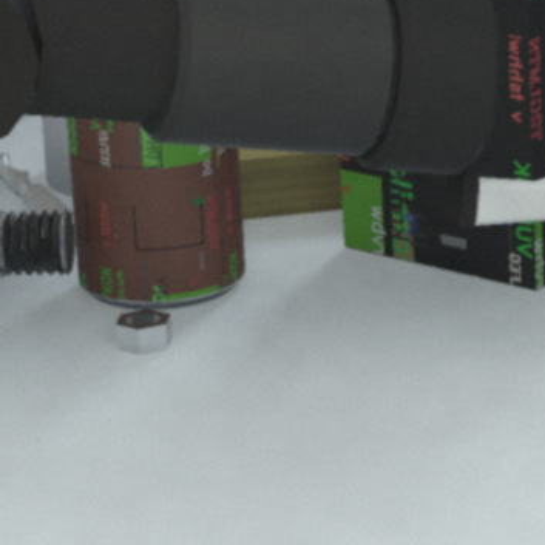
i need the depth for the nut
1.3 meters
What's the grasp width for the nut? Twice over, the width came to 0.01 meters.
0.01 meters
